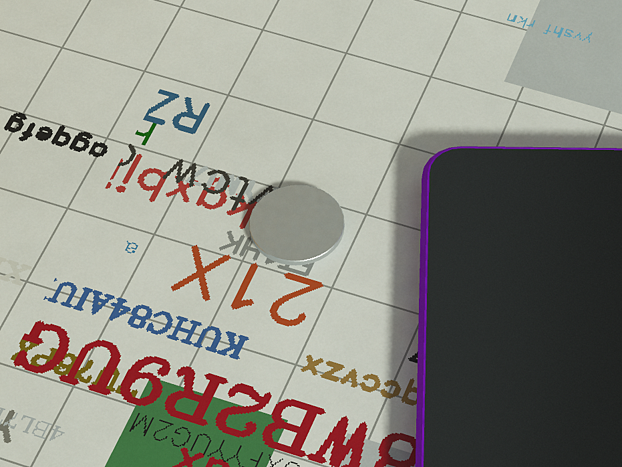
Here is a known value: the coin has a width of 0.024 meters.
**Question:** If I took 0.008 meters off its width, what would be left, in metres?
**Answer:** 0.016 meters

